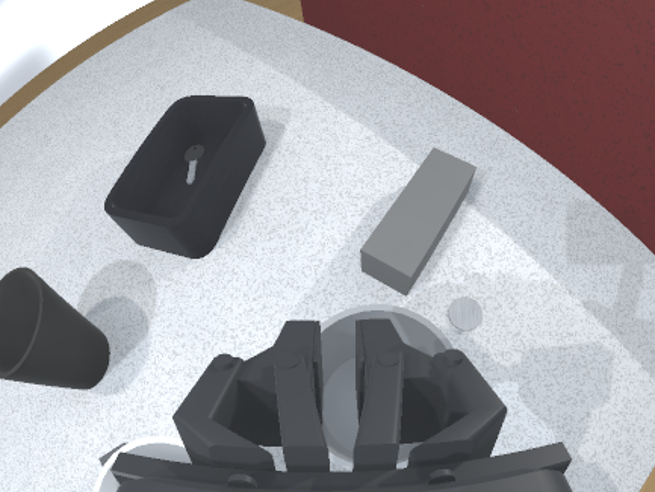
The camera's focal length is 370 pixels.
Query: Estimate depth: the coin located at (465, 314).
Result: 24.4cm
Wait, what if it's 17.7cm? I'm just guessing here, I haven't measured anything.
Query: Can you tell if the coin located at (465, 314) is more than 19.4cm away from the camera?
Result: yes
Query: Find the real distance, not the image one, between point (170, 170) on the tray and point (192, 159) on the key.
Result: 2.6cm
